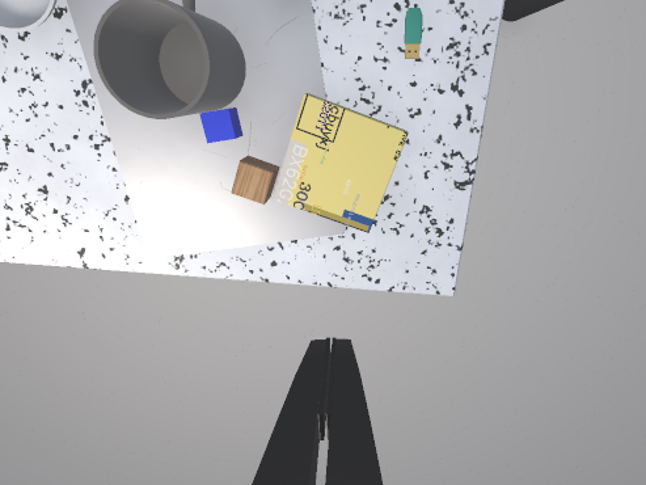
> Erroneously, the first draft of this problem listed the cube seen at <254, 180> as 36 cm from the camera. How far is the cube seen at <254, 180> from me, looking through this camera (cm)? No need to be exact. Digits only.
39
